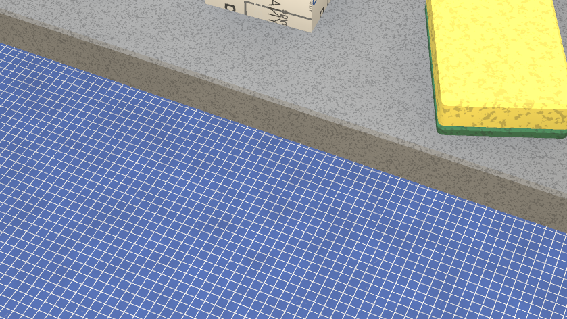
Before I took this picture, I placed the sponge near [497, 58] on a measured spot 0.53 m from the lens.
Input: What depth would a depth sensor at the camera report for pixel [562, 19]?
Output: 0.592 m
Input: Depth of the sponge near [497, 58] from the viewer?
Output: 0.53 m
